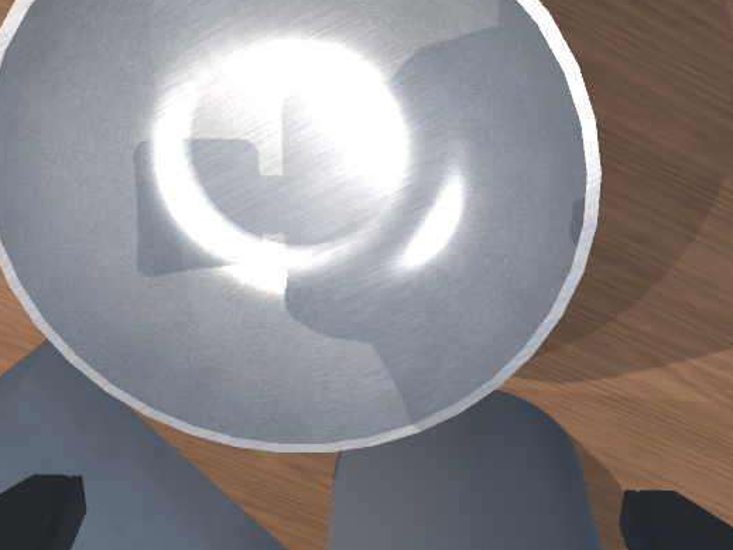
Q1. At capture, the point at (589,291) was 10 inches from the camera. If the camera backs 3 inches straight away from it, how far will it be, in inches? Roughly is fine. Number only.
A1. 13

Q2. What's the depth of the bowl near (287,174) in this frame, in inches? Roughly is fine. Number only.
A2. 9

